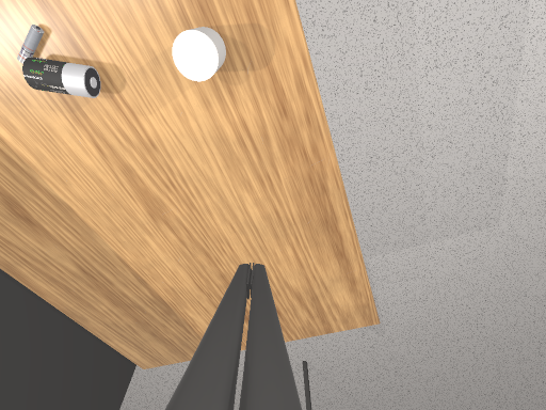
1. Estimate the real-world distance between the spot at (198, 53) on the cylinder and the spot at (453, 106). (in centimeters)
107.9
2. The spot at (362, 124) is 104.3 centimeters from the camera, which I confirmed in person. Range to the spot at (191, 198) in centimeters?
41.2
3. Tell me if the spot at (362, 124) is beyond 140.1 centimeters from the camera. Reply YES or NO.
NO
